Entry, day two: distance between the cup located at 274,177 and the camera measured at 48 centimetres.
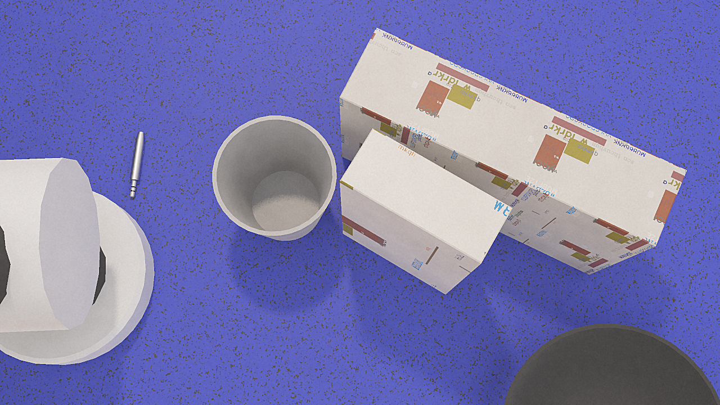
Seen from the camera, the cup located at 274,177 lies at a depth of 48 centimetres.
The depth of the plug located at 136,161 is 47.8 centimetres.
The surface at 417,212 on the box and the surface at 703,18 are 29.1 centimetres apart.
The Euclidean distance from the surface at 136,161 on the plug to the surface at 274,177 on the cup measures 8.6 centimetres.
